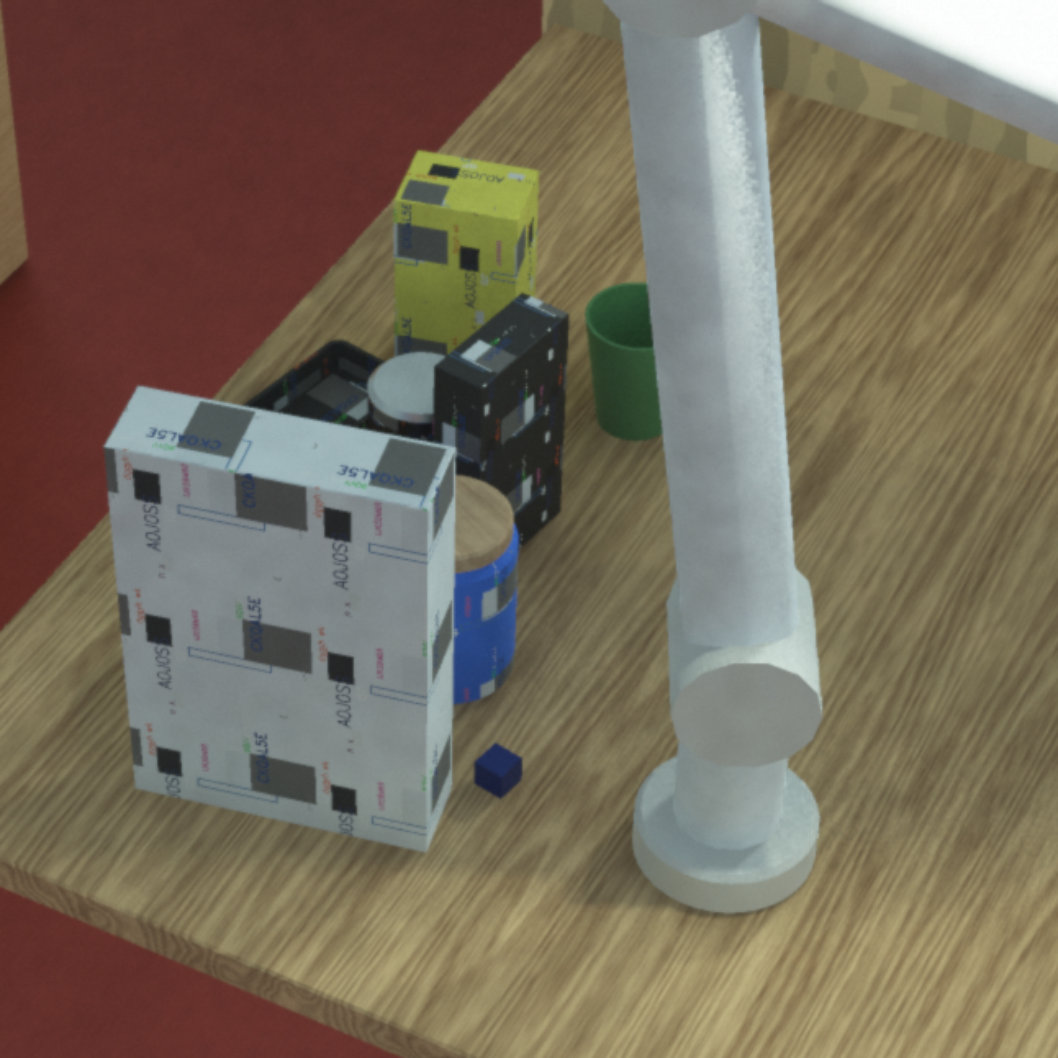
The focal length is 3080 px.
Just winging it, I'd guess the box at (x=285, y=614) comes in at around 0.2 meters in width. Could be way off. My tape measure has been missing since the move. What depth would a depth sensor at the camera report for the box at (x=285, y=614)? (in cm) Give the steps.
Real size ≈ 20.4 cm
Edge pixels: (119, 617), (452, 621)
Size in the image = √((452 − 119)² + (621 − 617)²) = 333 px
Depth = focal length × real size ÷ size in the image = 3080 × 20.4 ÷ 333 = 188.7 cm
